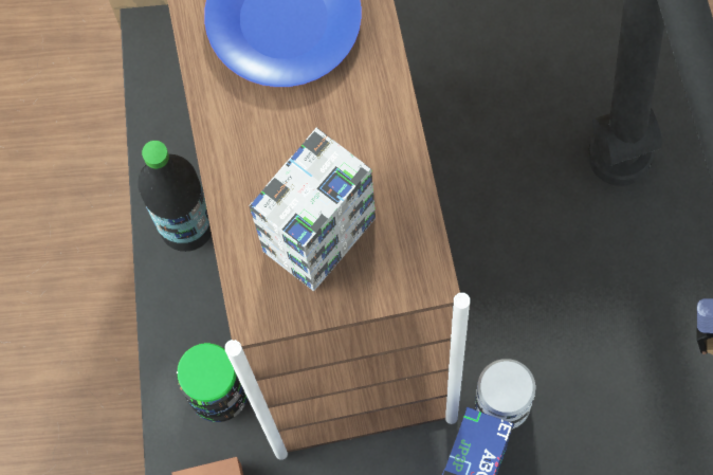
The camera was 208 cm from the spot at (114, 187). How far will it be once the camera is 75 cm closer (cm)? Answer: 133 cm
